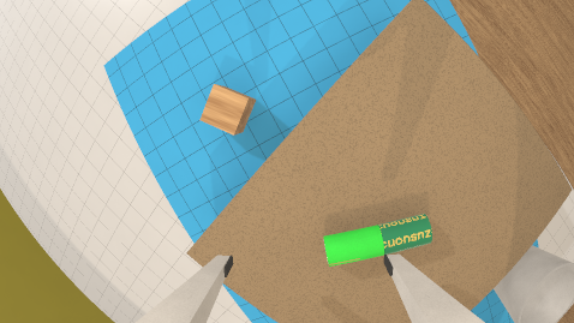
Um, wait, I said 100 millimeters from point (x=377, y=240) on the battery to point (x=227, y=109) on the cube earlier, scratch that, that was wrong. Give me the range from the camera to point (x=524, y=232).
188 millimeters.

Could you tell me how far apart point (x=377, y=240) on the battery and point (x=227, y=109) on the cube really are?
151 millimeters.

